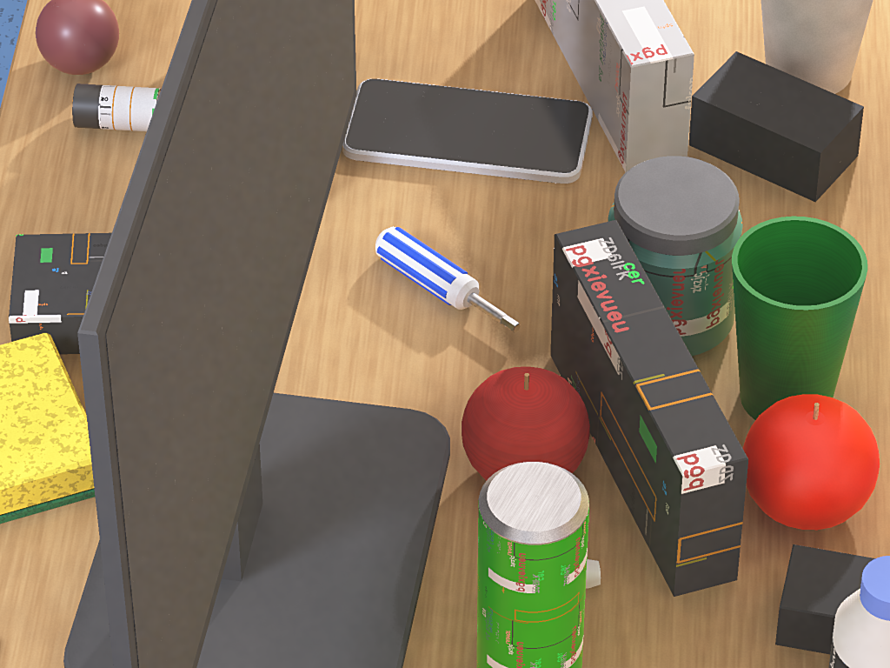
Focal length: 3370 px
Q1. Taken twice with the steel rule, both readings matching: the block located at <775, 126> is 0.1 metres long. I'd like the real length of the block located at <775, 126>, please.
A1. Based on your figure, 0.1 metres.

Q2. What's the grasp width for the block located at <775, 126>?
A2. 0.06 metres

